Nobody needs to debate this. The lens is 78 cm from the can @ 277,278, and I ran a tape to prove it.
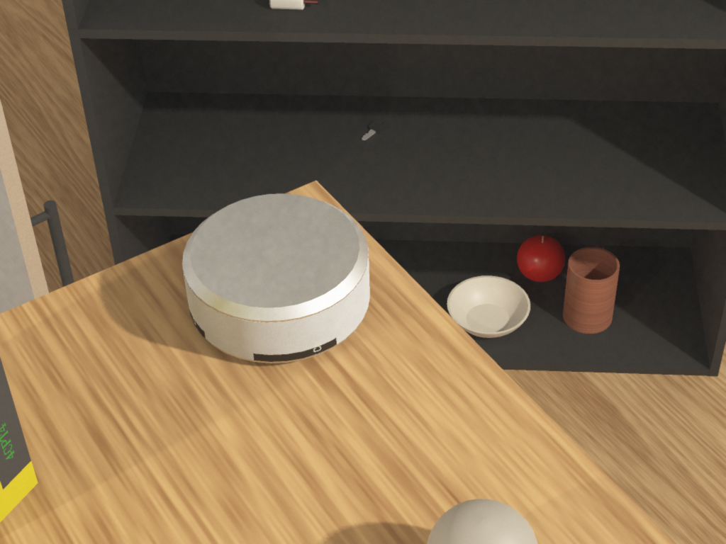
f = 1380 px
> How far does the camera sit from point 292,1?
188.4 cm
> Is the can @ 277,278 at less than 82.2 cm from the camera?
yes
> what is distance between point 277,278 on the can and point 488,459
15.6 cm
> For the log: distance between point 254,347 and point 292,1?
118 cm
